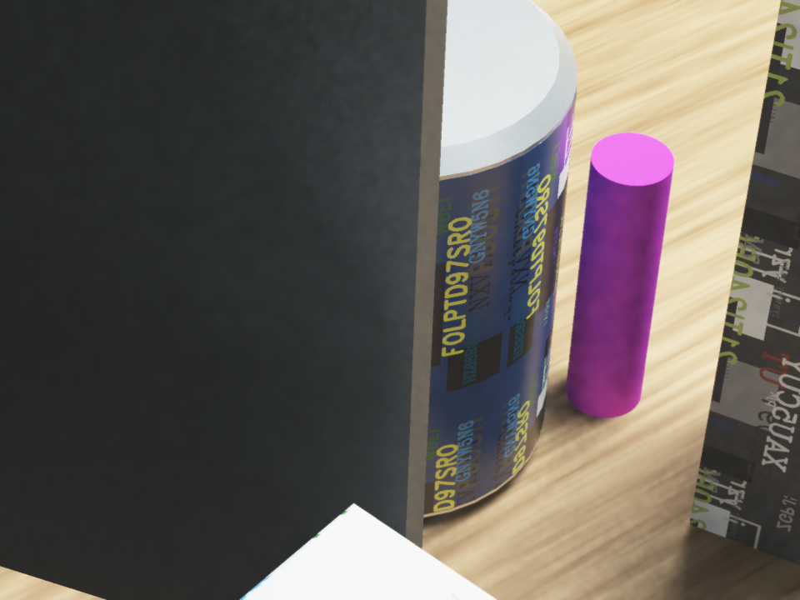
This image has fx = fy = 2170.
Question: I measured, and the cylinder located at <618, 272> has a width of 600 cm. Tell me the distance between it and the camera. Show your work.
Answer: 600 cm can't be right, so I'll go by the picture.
True size ≈ 1.8 cm
Edges: (578, 270), (656, 280)
Apparent size = √((656 - 578)² + (280 - 270)²) = 79 px
Distance from the camera = focal length · true size / apparent size = 2170 · 1.8 / 79 = 49.4 cm
